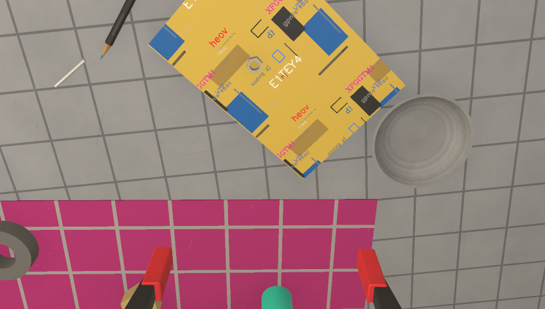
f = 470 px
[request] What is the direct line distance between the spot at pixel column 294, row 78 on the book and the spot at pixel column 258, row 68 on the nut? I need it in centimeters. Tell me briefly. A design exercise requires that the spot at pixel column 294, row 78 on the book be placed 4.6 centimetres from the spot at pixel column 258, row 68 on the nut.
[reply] Around 3.6 centimetres, point to point.
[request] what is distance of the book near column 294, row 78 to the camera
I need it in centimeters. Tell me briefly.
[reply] Approximately 43.6 centimetres.
